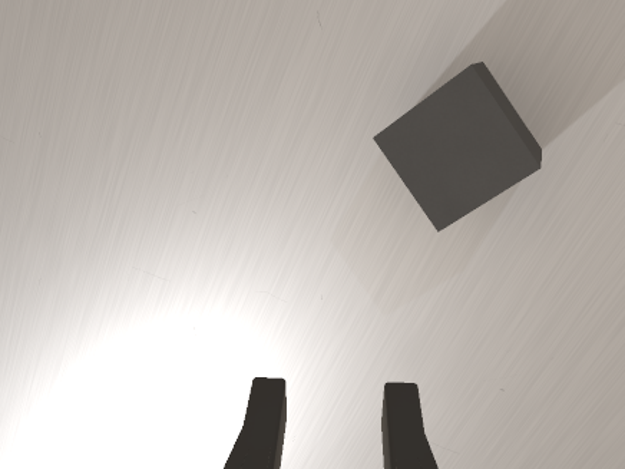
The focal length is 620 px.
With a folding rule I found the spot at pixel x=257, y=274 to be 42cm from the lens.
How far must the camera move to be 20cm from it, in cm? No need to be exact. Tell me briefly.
That comes to 22cm.
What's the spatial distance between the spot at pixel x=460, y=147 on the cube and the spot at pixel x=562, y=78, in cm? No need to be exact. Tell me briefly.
Straight line: 8cm.
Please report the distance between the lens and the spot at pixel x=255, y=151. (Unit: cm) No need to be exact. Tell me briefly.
Depth: 40cm.
